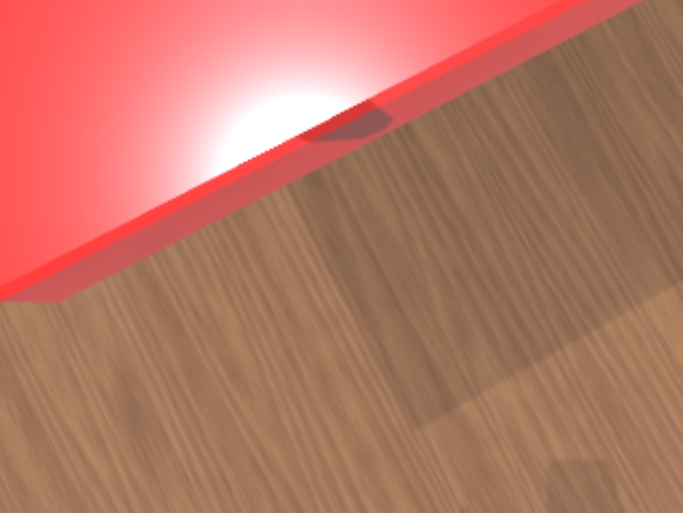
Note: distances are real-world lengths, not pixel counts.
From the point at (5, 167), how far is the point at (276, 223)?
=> around 873 mm
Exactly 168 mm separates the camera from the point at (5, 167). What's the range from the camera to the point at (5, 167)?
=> 168 mm
